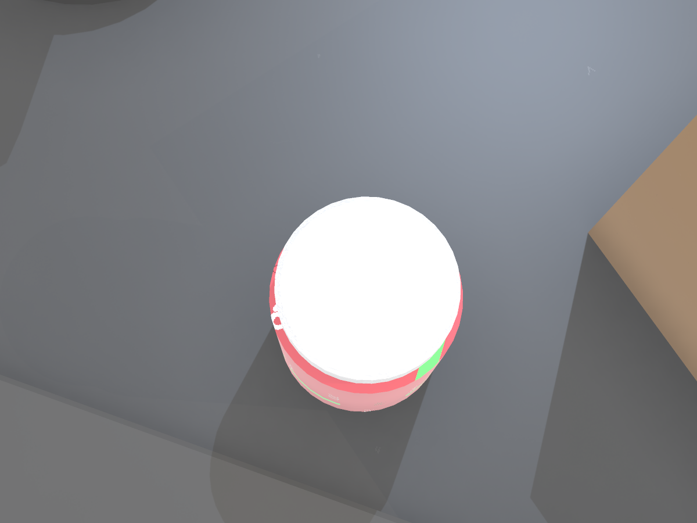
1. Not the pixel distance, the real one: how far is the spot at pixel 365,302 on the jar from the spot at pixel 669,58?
They're about 8.2 inches apart.
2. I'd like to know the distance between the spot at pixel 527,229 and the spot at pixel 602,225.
Just about 1.3 inches.
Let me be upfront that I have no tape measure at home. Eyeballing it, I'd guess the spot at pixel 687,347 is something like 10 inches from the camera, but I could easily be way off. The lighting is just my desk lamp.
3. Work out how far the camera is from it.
About 18.6 inches.
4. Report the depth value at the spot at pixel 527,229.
Close to 19.6 inches.
